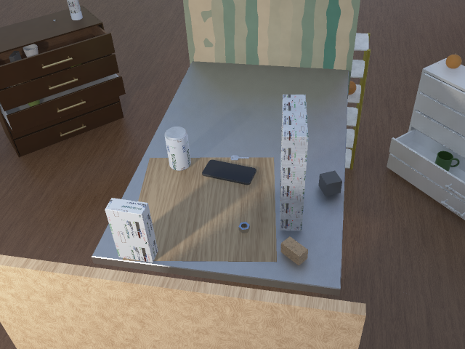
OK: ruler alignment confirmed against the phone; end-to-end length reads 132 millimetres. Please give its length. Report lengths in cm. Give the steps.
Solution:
True size: about 13.2 cm, as given
There's nothing to calculate: the length is 13.2 cm.
